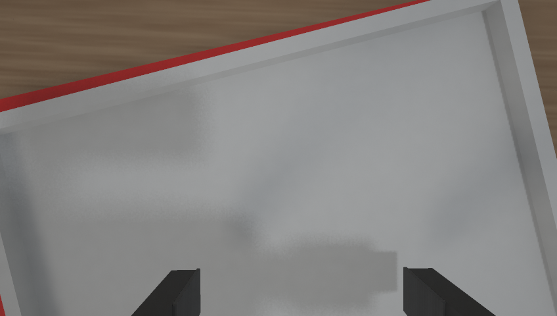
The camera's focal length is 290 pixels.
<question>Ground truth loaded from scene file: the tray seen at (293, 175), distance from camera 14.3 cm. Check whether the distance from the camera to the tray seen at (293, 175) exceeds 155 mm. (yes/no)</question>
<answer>no</answer>
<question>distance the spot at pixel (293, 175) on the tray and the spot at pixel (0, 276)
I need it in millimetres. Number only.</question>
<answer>144</answer>
